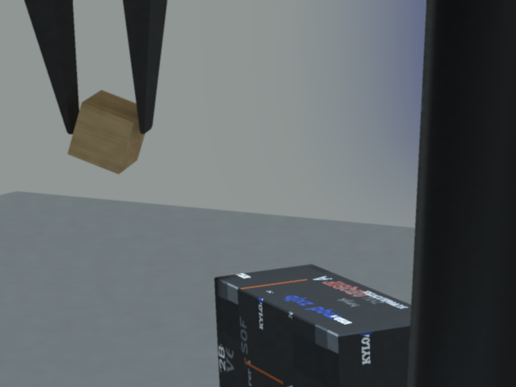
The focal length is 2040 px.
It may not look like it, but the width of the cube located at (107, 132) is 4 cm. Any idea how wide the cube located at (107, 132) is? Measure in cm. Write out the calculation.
True size = 4.0 cm (your figure)
So the width is 4.0 cm.
